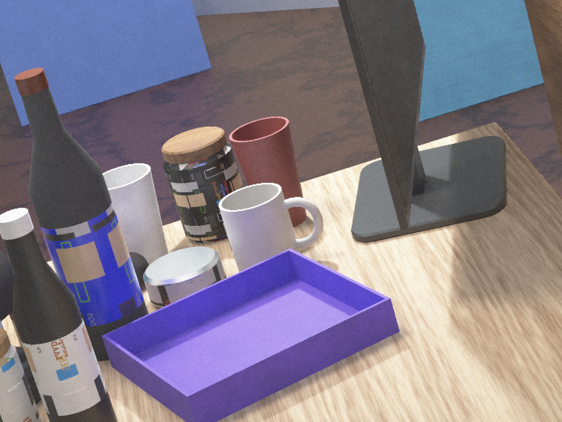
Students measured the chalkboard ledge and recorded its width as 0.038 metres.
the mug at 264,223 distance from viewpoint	2.07 metres
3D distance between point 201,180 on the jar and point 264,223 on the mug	0.15 metres
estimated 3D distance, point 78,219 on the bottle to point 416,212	0.38 metres
